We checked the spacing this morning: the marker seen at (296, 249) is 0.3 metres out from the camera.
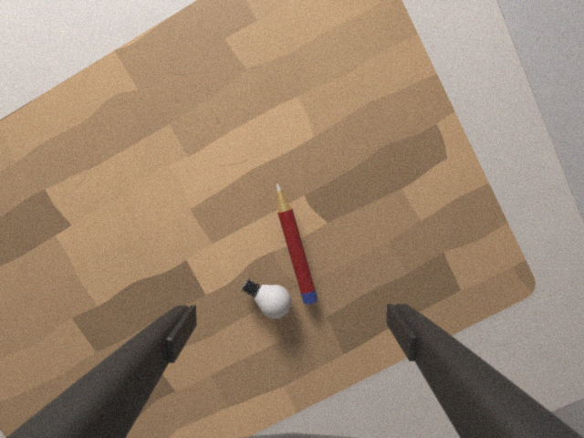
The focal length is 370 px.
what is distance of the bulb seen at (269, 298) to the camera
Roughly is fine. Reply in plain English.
The depth is 0.29 metres.
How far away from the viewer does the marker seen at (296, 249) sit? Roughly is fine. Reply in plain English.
0.3 metres from the camera.
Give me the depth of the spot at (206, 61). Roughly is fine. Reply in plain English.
That's 0.29 metres.
